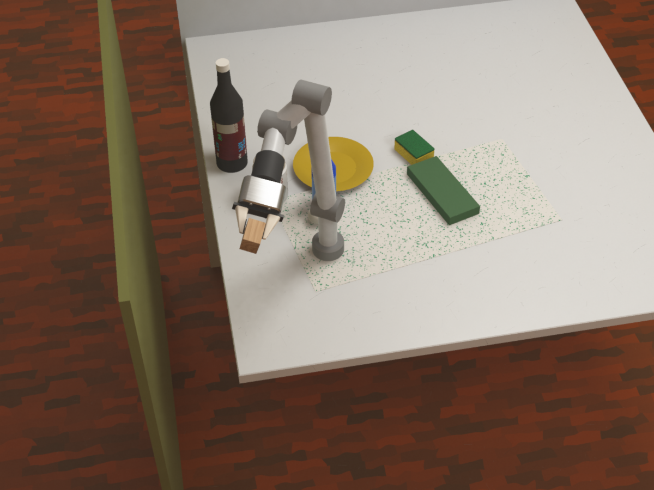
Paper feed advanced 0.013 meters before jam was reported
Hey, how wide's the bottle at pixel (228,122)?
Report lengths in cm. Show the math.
Distance ≈ 250.3 cm
Edges: (211, 116), (243, 114)
Size in pixels = √((243 − 211)² + (116 − 114)²) = 32 px
Focal length ≈ 1090 px
Actual size = distance × size in pixels ÷ focal length = 250.3 × 32 ÷ 1090 = 7.3 cm
